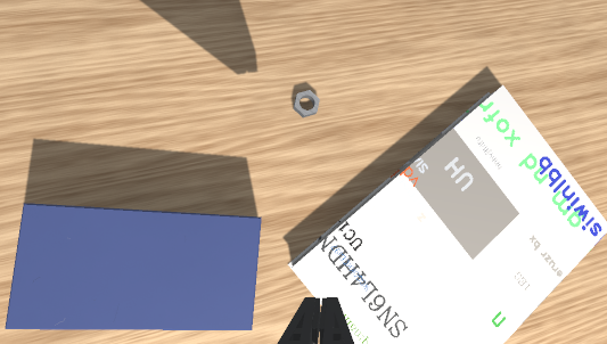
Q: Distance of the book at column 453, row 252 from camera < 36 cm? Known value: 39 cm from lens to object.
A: No
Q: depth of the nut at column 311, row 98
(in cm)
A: 41
